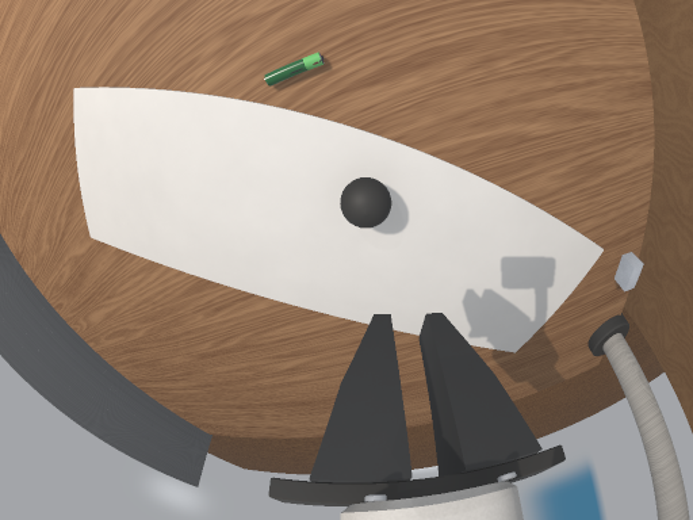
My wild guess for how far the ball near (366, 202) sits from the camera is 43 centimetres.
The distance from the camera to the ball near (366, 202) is 19 centimetres.
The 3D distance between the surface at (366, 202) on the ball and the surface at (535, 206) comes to 17 centimetres.
